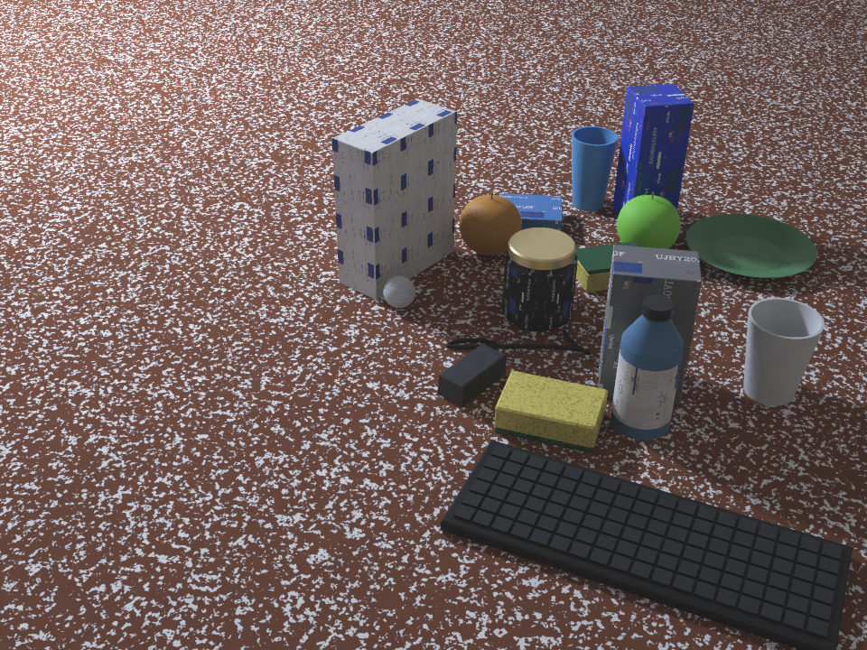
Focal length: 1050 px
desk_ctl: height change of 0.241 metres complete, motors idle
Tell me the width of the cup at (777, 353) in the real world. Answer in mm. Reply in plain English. Looks like 68 mm.
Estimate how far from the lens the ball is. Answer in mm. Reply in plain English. Its depth is about 1280 mm.
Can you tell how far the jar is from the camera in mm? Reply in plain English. Estimated at 1218 mm.
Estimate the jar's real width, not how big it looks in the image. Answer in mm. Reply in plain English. Just about 83 mm.
